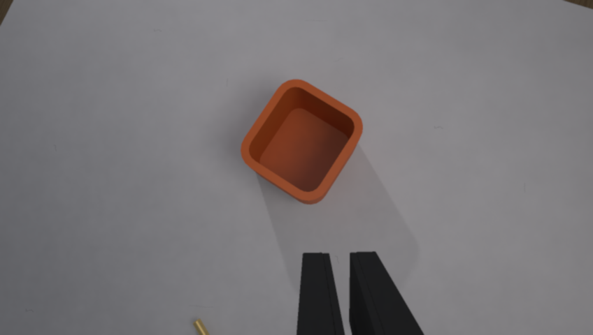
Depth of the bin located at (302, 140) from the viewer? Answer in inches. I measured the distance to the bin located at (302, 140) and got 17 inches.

The depth is 17 inches.

